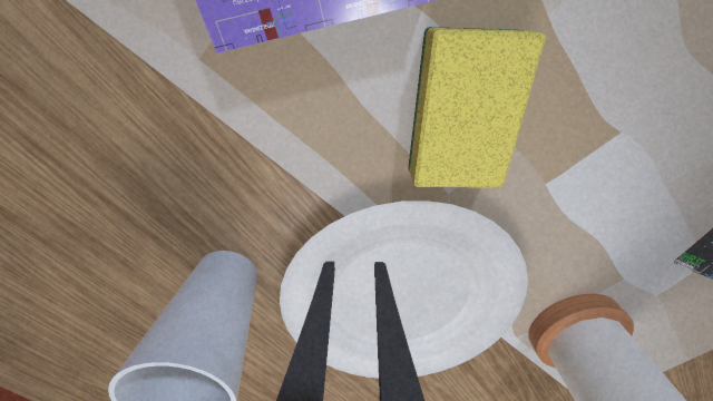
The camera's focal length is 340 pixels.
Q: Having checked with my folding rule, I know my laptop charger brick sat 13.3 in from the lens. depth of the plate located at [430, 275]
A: 11.4 in.
